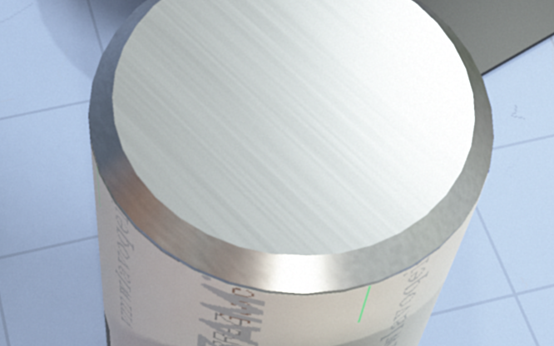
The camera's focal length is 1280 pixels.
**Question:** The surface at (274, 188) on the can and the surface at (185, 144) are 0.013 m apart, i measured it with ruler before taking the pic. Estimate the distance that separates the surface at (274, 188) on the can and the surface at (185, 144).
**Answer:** 0.013 m

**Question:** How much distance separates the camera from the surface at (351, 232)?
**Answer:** 0.161 m

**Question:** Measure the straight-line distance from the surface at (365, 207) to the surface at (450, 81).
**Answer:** 0.024 m

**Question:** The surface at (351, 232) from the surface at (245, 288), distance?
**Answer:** 0.015 m

